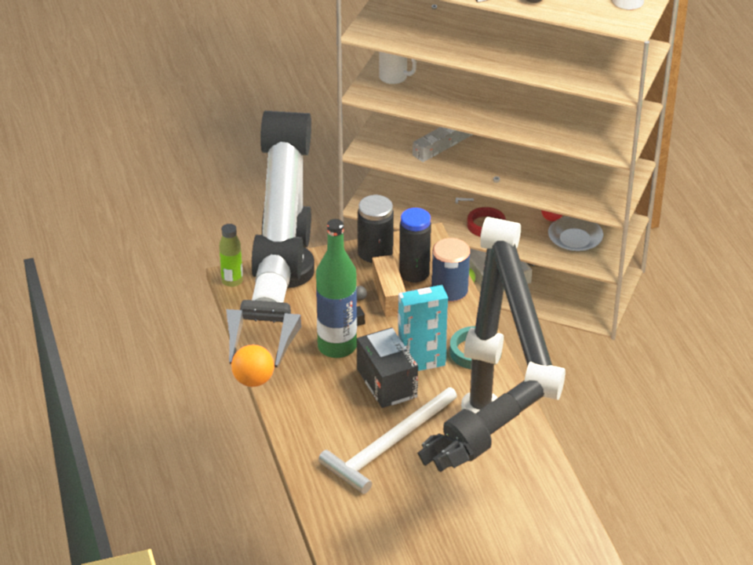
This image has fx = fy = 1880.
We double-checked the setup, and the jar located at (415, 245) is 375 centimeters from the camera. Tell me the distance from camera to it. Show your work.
Depth = 375.0 cm (your figure)
So the depth is 375.0 cm.
